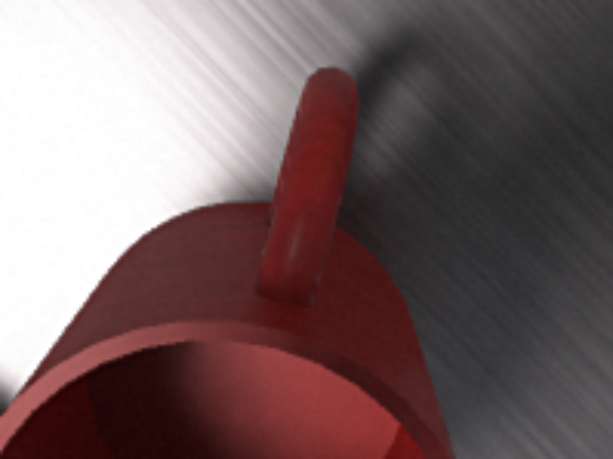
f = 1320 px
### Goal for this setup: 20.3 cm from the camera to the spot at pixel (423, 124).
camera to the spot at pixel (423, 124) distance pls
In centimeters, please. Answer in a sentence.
The camera is 30.5 cm from the spot at pixel (423, 124).

